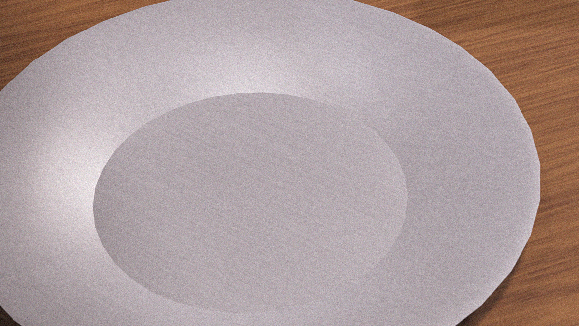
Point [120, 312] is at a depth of 27 cm.
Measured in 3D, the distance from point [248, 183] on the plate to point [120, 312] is 6 cm.
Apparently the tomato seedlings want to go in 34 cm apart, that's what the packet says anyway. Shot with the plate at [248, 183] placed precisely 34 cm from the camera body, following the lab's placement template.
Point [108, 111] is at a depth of 36 cm.
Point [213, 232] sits 33 cm from the camera.
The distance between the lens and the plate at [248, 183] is 34 cm.
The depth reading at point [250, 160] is 35 cm.
